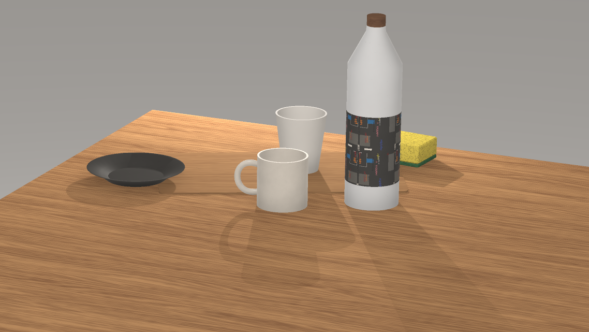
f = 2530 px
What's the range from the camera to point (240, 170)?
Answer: approximately 4.1 metres
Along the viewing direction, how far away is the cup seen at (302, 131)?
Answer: approximately 4.2 metres
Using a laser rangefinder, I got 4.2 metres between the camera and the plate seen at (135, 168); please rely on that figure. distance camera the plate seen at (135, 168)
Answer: 4.2 metres
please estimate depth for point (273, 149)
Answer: approximately 4.1 metres
